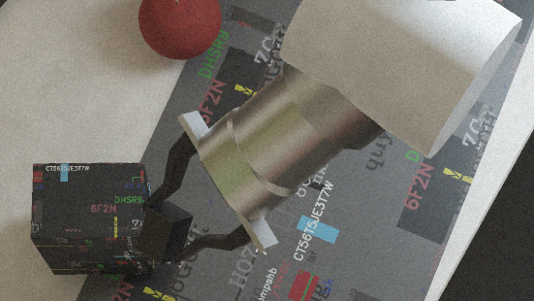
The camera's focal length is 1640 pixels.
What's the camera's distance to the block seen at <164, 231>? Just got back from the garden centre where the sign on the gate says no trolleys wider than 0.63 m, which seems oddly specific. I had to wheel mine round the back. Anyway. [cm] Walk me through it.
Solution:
Real size: about 3.4 cm
Opposite edges: (141, 225), (185, 238)
Size in the image = sqrt((185 - 141)^2 + (238 - 225)^2) = 46 px
Depth = focal length * real size / size in the image = 1640 * 3.4 / 46 = 121.2 cm
